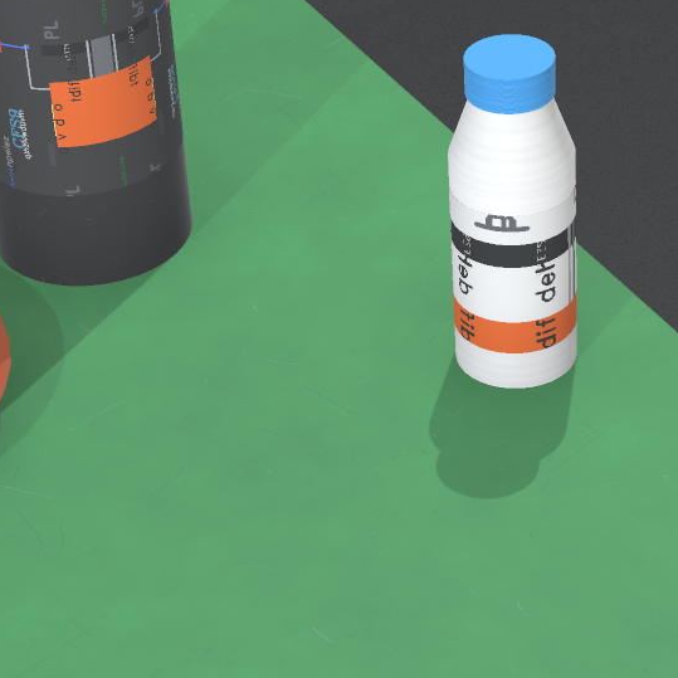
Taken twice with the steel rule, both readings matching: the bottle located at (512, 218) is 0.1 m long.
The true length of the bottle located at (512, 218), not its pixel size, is 0.1 m.
